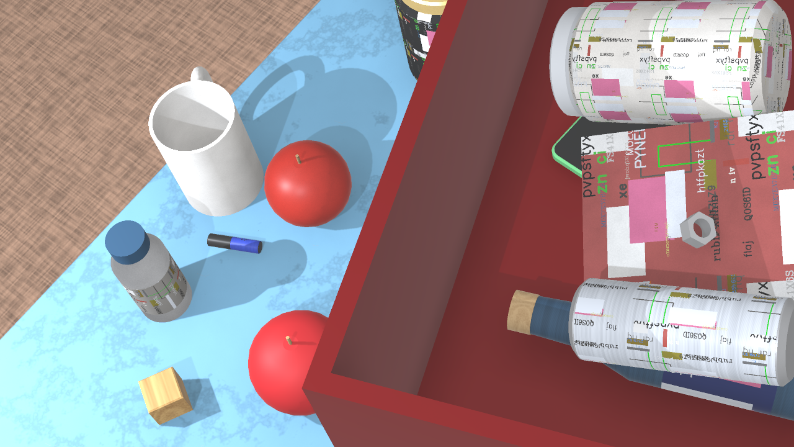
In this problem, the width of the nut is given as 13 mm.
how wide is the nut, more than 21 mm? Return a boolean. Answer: false
